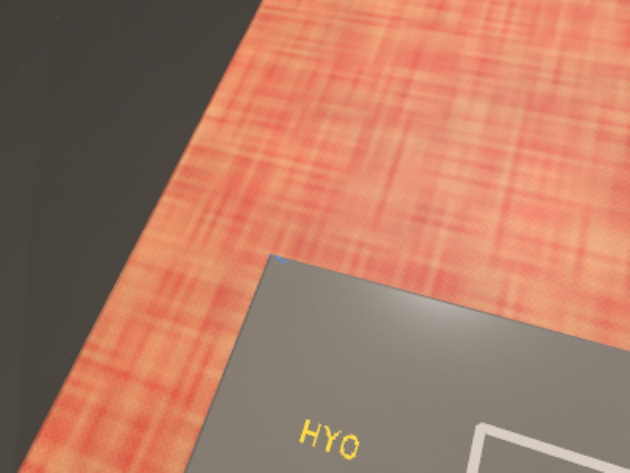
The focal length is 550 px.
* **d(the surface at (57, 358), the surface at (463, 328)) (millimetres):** 887
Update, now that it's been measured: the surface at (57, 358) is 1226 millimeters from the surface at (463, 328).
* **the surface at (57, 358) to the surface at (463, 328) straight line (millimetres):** 1226
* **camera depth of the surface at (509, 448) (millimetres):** 142
